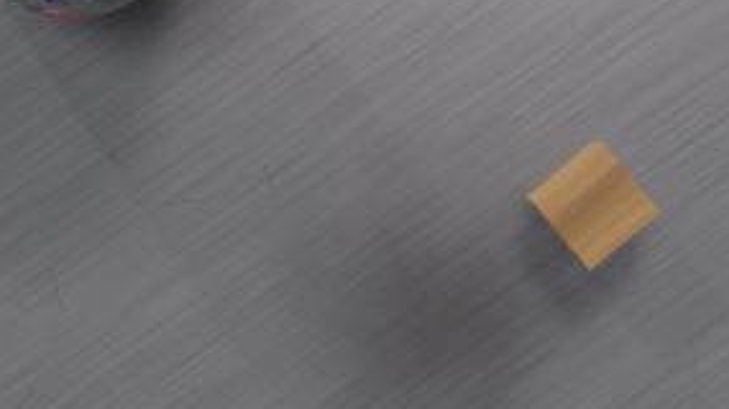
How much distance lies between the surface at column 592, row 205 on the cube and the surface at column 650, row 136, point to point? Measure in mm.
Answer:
43 mm
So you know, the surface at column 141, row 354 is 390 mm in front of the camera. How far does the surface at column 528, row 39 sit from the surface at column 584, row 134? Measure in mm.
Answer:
36 mm
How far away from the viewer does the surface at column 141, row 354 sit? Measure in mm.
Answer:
390 mm
